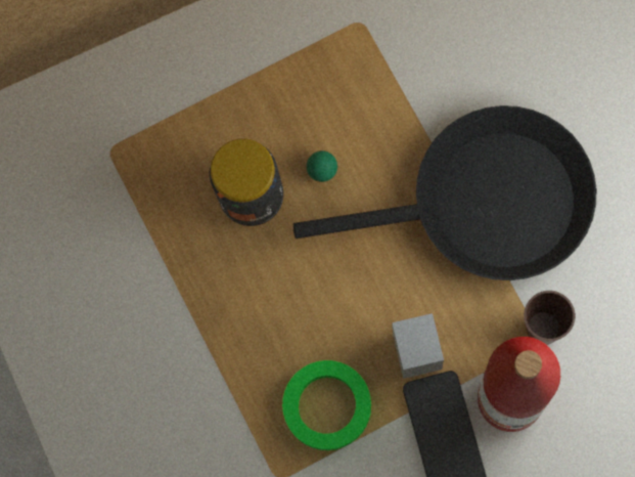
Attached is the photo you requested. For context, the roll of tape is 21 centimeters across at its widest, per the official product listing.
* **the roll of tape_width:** 21 centimeters.
